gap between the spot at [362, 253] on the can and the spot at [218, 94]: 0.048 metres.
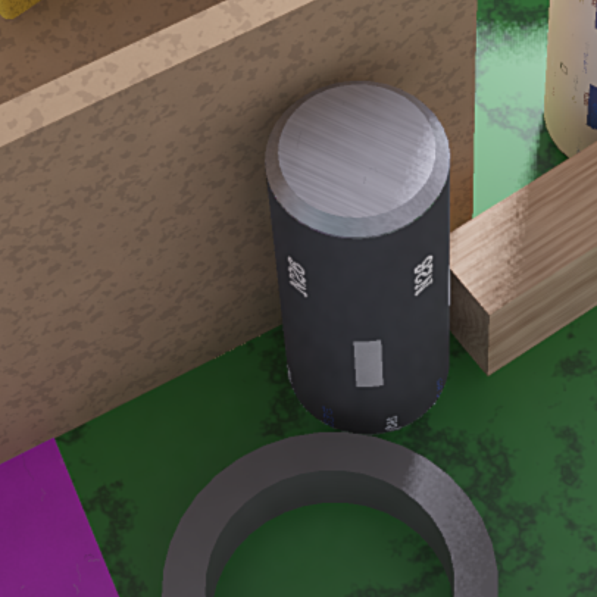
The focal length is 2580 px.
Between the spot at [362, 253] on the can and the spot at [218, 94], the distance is 0.048 metres.
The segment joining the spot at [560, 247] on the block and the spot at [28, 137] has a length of 0.158 metres.
